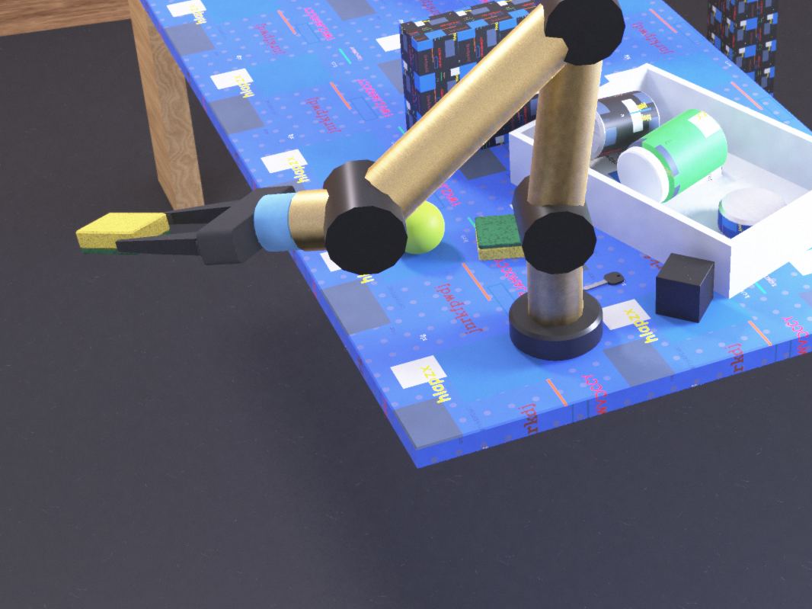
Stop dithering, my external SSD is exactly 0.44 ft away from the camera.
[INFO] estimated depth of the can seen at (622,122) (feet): 7.7
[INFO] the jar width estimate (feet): 0.3
